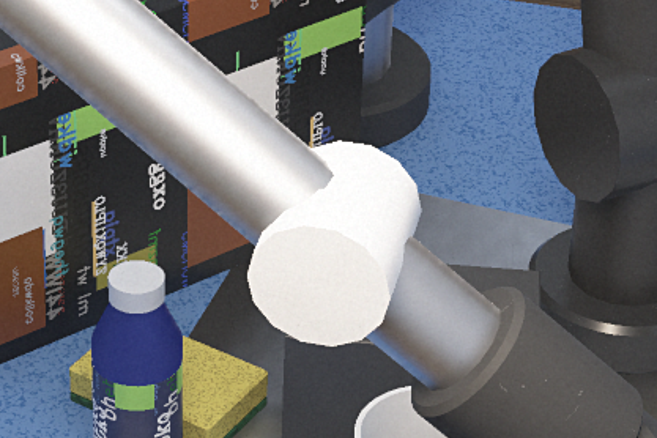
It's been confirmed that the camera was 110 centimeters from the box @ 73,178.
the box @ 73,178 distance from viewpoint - 110 centimeters
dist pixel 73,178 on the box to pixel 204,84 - 37.6 centimeters
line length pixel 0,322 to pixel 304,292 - 40.7 centimeters
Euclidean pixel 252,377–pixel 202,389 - 2.4 centimeters
